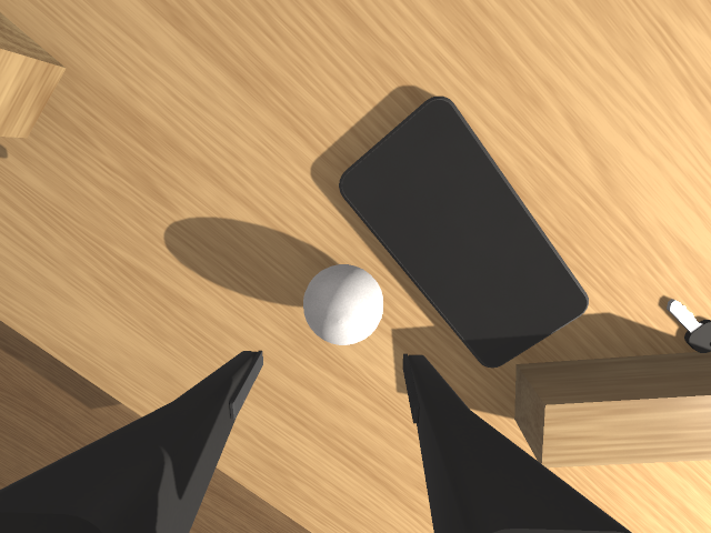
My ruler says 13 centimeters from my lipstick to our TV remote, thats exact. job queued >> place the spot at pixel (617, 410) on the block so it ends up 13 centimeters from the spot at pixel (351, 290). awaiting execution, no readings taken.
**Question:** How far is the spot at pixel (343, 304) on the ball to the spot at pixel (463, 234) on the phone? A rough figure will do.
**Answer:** 8 centimeters.

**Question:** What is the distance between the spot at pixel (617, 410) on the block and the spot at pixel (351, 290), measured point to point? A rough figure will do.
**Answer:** 15 centimeters.

